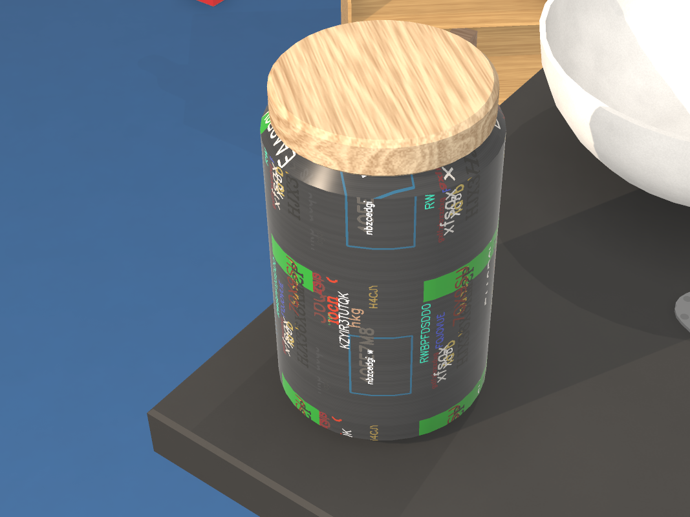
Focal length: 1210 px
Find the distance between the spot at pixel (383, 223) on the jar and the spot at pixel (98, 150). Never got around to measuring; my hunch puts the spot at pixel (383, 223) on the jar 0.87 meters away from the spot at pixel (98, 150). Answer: 1.706 meters
